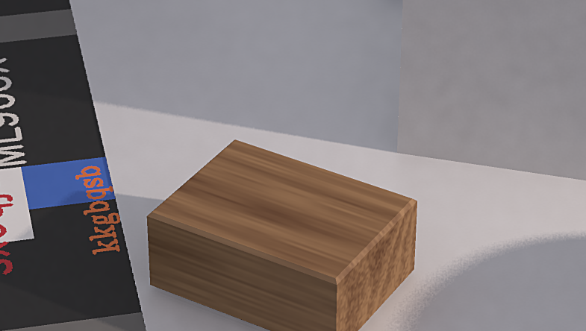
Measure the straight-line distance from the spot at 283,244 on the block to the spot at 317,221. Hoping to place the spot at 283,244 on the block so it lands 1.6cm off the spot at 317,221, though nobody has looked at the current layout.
Roughly 1.4cm
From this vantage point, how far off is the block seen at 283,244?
Roughly 50.7cm
